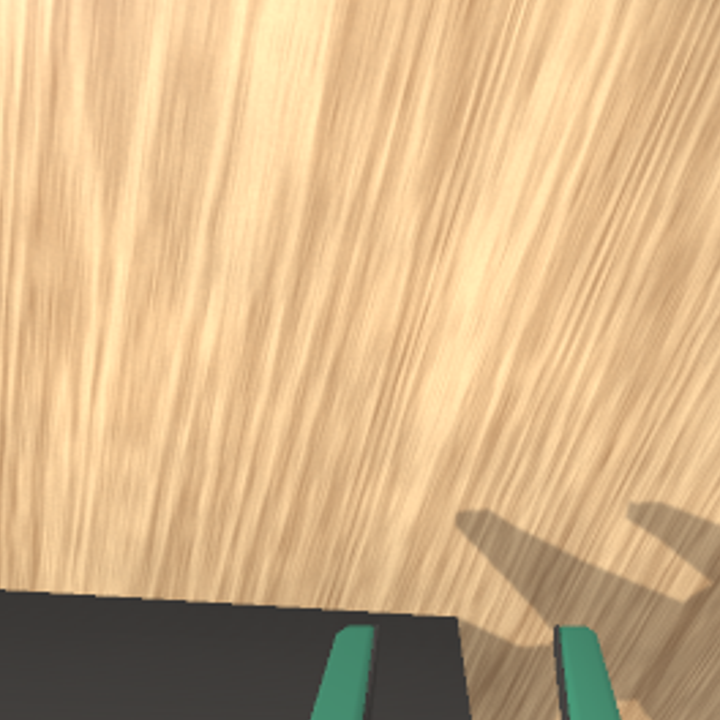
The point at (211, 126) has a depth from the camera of 14.4cm.
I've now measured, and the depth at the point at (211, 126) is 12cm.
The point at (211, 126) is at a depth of 12cm.
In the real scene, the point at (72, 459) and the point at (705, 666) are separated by 14.9cm, point to point.
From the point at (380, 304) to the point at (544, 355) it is 3.1cm.
